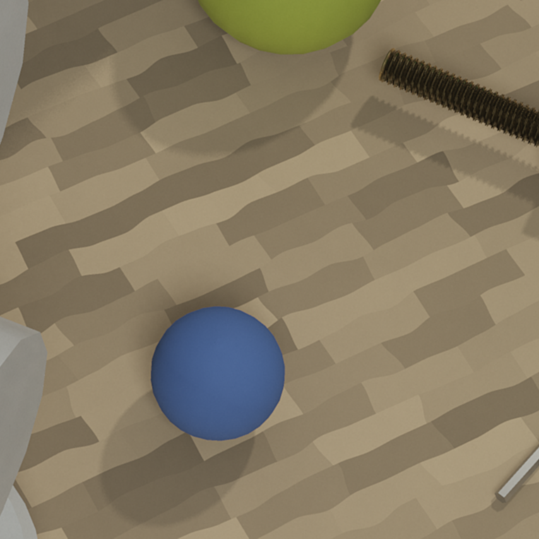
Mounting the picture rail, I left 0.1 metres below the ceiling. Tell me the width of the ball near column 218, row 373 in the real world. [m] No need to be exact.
0.04
